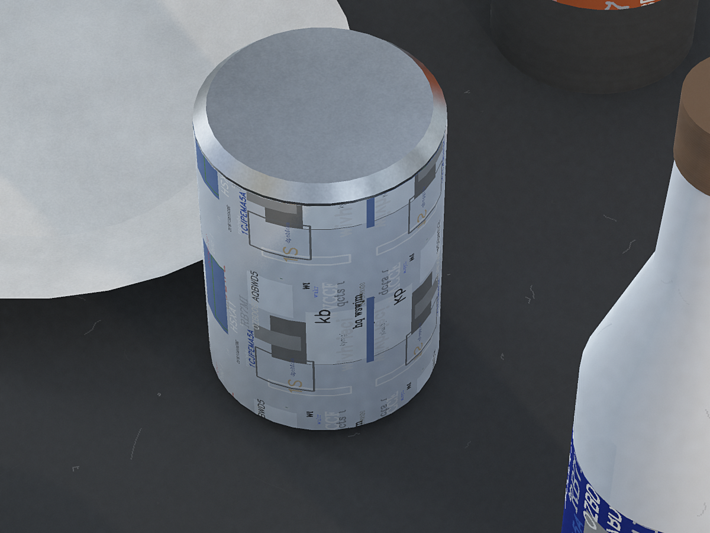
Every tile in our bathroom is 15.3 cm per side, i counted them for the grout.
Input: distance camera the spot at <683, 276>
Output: 49.9 cm
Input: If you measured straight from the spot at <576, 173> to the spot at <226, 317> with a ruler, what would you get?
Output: 16.2 cm
